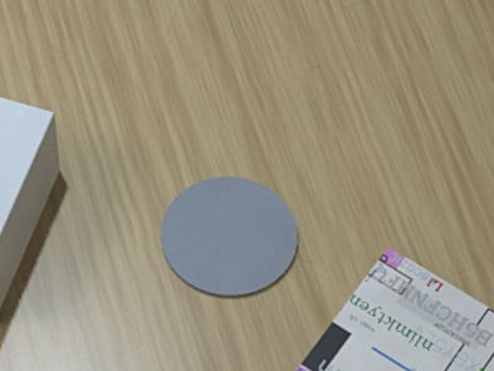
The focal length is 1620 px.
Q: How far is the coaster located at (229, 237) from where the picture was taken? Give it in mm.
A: The coaster located at (229, 237) sits 1129 mm from the camera.
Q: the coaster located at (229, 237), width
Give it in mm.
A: Width-wise, the coaster located at (229, 237) comes in at 95 mm.
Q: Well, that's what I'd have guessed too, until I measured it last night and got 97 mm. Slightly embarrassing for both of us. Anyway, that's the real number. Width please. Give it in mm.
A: The width across the coaster located at (229, 237) works out to 97 mm.
